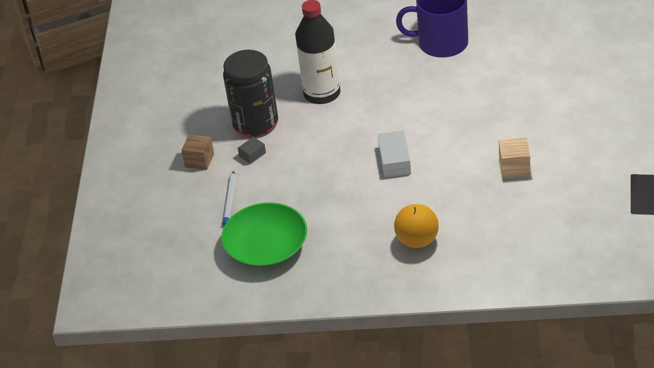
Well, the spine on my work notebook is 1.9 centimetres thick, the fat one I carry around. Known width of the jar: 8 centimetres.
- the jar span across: 8 centimetres
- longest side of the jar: 15 centimetres
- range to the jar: 253 centimetres
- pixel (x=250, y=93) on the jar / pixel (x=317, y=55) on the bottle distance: 14 centimetres
